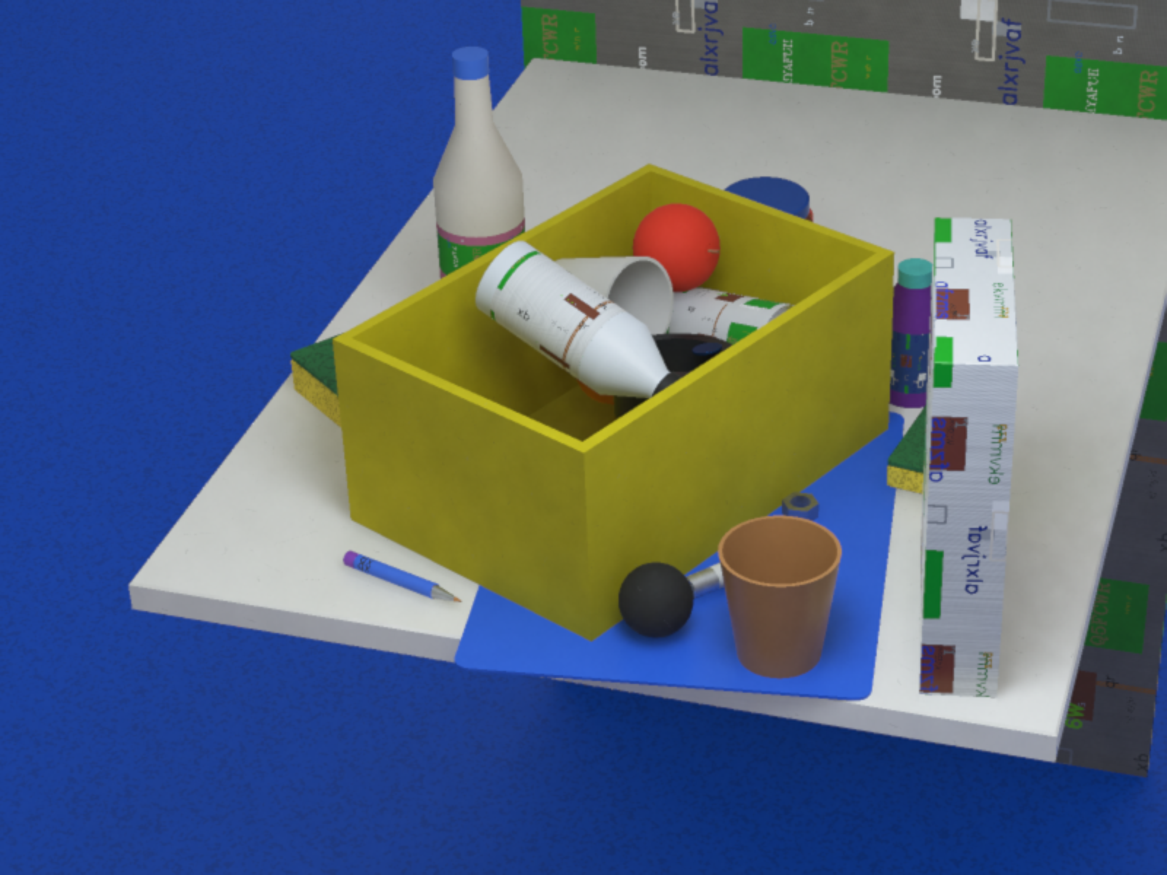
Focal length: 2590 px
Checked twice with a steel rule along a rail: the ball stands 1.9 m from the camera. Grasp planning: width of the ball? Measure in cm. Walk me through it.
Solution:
Distance from the camera = 190.0 cm (as stated)
Edge pixels: (619, 600), (692, 600)
Apparent size = 692 - 619 = 73 px
Physical size = distance from the camera * apparent size / focal length = 190.0 * 73 / 2590 = 5.4 cm
